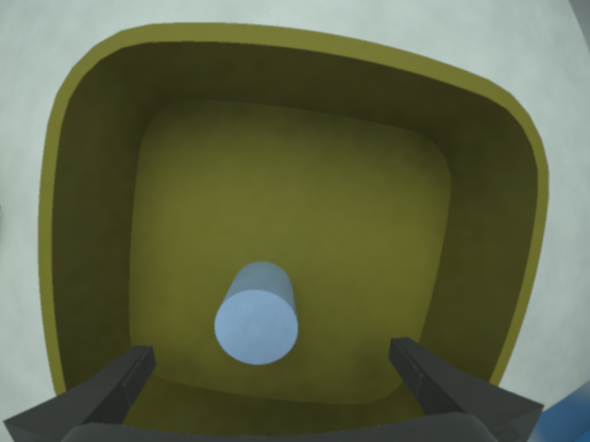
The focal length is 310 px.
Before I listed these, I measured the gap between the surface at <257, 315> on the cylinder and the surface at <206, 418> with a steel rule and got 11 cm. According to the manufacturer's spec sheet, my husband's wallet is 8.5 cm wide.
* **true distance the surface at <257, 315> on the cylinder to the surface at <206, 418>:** 11 cm.
